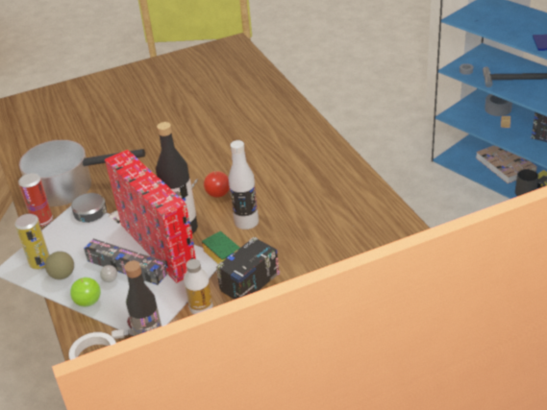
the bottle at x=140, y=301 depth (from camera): 163.5 cm
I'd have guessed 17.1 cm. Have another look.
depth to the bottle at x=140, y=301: 163.5 cm
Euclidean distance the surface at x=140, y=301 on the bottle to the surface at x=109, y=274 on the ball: 27.7 cm
